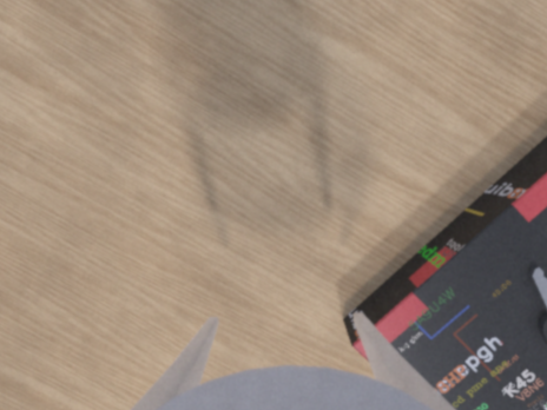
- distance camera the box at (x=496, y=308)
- The camera is 15.4 centimetres from the box at (x=496, y=308).
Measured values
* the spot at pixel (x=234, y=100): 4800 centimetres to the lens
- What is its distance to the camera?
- It looks closer to 16.3 centimetres, so I'd double-check that 4800 centimetres.
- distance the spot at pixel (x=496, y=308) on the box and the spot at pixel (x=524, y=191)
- Straight line: 6.8 centimetres.
